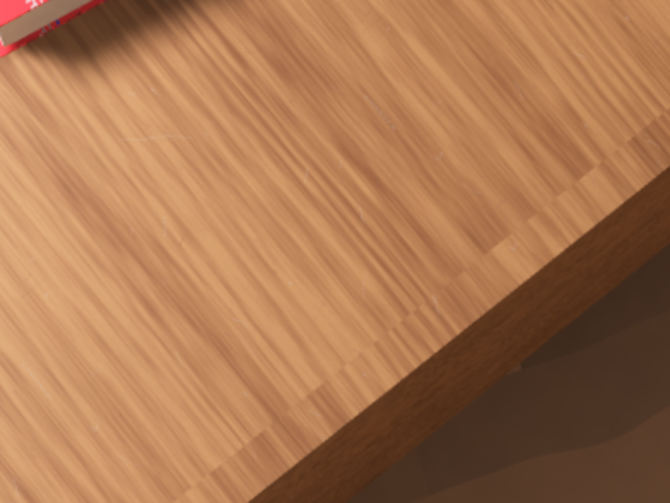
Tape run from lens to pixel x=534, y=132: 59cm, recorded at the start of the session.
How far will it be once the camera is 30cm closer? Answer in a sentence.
It works out to 29cm.
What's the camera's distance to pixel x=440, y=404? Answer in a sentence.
The camera is 75.7cm from pixel x=440, y=404.
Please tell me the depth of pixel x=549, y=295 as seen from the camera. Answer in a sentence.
The camera is 68cm from pixel x=549, y=295.
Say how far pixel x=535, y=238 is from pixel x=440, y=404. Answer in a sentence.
I get 18cm.
